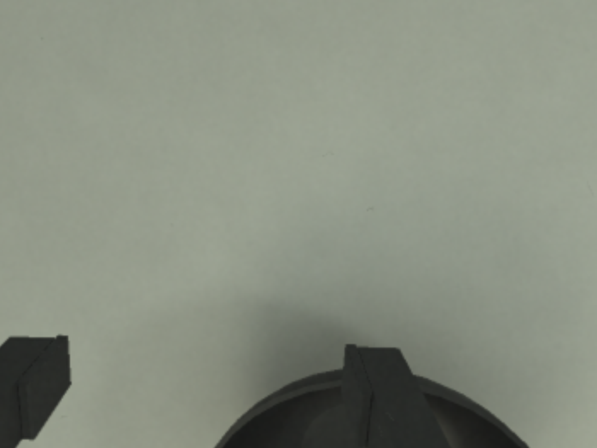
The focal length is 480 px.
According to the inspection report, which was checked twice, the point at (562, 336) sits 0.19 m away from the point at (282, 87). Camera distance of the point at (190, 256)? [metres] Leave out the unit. 0.25
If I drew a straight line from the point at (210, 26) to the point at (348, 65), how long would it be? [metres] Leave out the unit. 0.07
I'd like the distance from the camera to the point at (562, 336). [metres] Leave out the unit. 0.26
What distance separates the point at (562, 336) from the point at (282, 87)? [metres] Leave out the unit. 0.19
